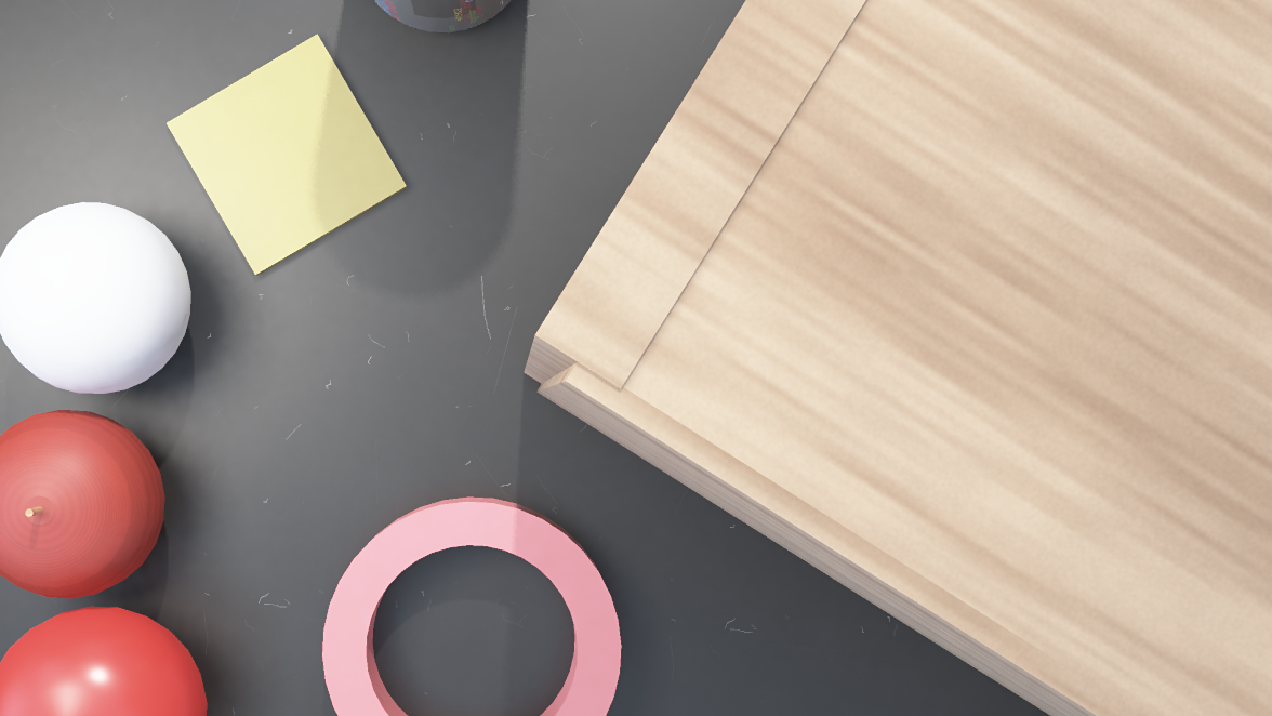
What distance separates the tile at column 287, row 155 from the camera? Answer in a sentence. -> The distance from the camera to the tile at column 287, row 155 is 528mm.
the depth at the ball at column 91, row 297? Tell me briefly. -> The ball at column 91, row 297 sits 467mm from the camera.
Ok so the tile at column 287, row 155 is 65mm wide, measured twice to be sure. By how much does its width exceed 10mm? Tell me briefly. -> That would be 55mm.
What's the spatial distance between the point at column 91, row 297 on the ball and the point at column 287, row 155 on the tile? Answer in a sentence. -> In the real scene, the point at column 91, row 297 on the ball and the point at column 287, row 155 on the tile are separated by 101mm, point to point.
